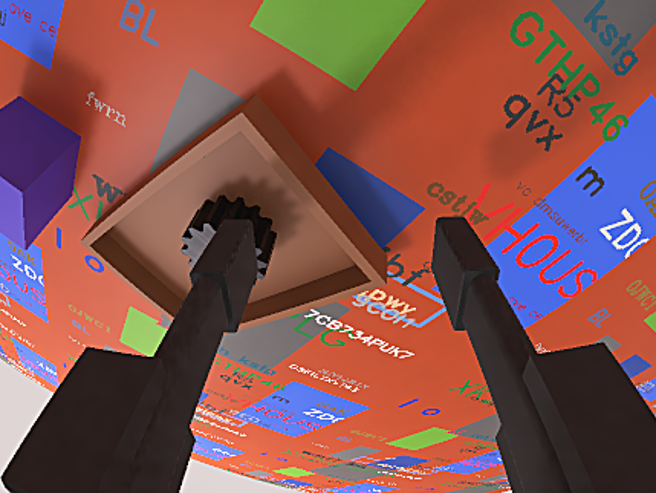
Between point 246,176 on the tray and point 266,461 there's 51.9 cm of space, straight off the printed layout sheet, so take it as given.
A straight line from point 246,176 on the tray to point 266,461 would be 51.9 cm long.
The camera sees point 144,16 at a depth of 11.3 cm.
